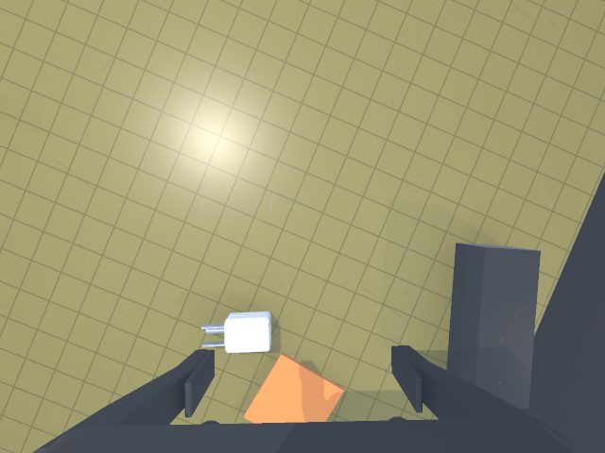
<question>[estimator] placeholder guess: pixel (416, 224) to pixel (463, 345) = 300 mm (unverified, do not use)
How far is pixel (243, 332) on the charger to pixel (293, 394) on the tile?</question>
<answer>69 mm</answer>
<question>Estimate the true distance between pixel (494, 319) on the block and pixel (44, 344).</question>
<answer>326 mm</answer>
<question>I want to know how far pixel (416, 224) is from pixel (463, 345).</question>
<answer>94 mm</answer>
